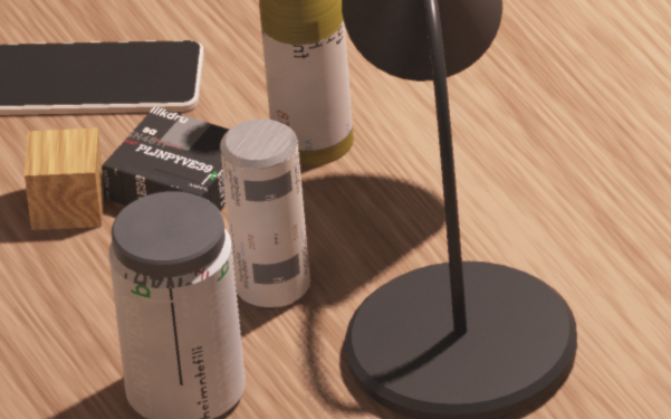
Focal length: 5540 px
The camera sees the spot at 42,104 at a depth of 4.1m.
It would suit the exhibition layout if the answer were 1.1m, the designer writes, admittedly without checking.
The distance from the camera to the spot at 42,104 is 4.1m.
